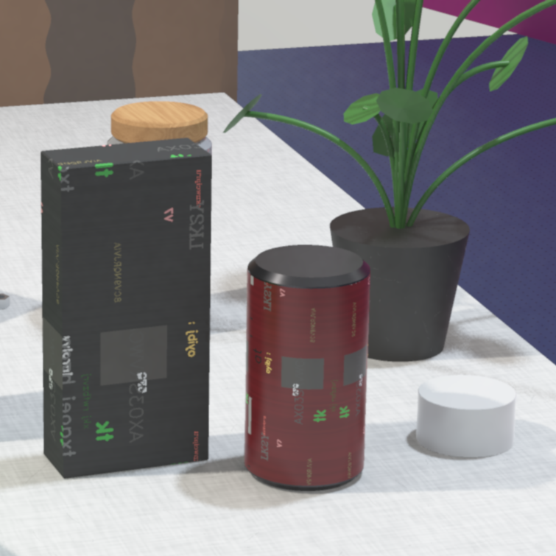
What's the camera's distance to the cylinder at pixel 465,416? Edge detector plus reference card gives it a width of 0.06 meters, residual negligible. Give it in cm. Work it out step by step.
Actual size ≈ 6.0 cm (from the question)
Opposite edges: (416, 414), (515, 418)
Size in the image = √((515 − 416)² + (418 − 414)²) = 99 px
Focal length ≈ 2570 px
Distance = focal length × actual size ÷ size in the image = 2570 × 6.0 ÷ 99 = 155.8 cm
